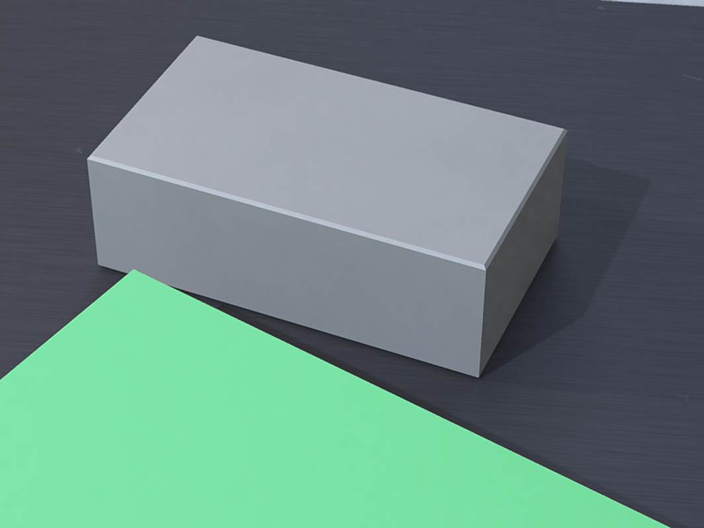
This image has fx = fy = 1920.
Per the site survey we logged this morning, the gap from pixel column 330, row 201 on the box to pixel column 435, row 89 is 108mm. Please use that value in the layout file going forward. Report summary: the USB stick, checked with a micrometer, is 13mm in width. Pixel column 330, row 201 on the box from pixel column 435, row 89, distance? 108mm
